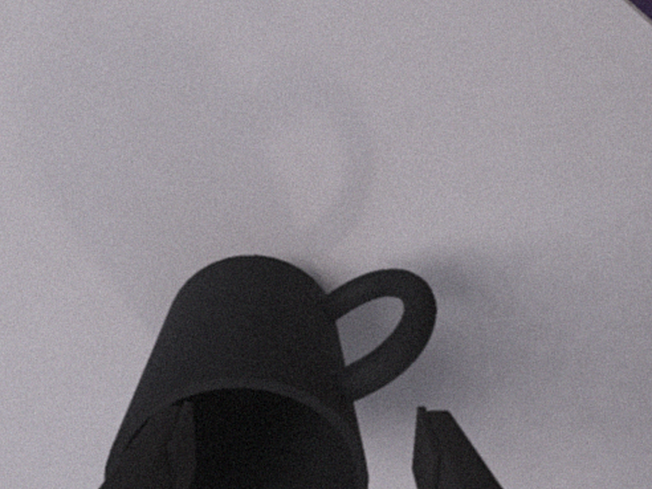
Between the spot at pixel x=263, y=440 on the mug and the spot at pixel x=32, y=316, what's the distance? ~105mm
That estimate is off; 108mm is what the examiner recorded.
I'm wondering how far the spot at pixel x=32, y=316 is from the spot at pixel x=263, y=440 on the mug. 108mm
